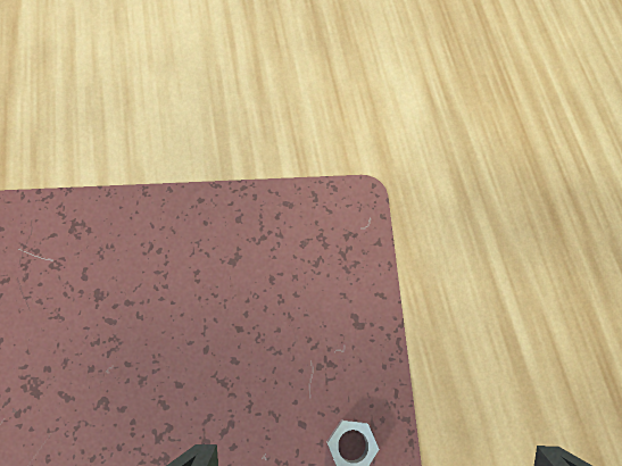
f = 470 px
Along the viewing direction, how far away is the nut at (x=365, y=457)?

164 mm

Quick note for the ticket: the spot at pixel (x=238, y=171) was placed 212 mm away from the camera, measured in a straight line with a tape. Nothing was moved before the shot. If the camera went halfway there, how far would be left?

106 mm

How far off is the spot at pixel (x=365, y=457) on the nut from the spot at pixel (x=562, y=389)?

84 mm

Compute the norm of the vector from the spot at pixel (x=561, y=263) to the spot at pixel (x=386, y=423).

102 mm

